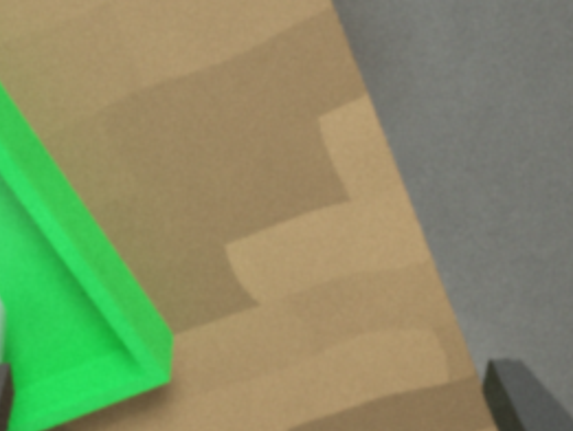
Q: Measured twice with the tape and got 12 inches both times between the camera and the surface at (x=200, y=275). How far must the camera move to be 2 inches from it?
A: It works out to 10 inches.
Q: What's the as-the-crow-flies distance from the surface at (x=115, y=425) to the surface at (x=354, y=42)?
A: I get 34.2 inches.
